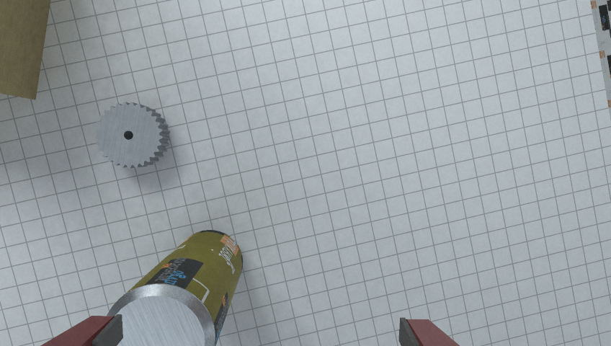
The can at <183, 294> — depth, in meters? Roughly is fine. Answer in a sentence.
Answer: The camera is 0.18 meters from the can at <183, 294>.
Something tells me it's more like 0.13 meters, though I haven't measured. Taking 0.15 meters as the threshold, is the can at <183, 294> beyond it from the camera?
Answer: yes
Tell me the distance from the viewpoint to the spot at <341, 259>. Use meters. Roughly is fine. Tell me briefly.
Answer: 0.31 meters.
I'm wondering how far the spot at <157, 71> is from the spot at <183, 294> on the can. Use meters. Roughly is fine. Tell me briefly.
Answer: approx 0.19 meters
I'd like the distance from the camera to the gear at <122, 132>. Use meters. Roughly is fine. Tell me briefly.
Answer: Close to 0.28 meters.
